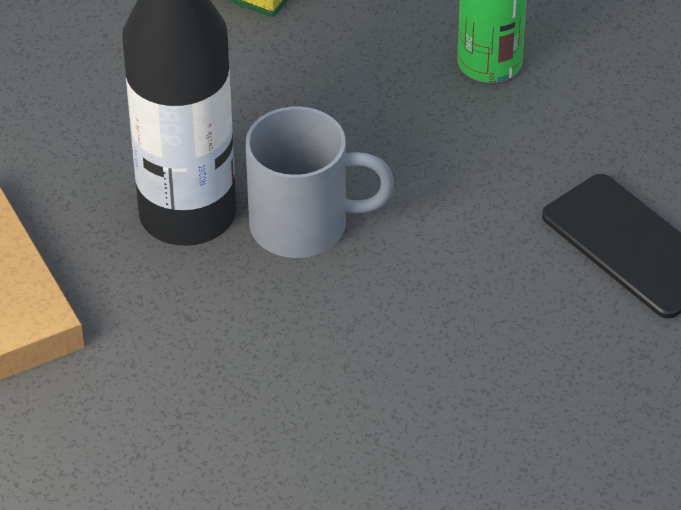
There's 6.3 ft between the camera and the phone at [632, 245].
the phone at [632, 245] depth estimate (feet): 6.3
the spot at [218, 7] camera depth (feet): 6.9
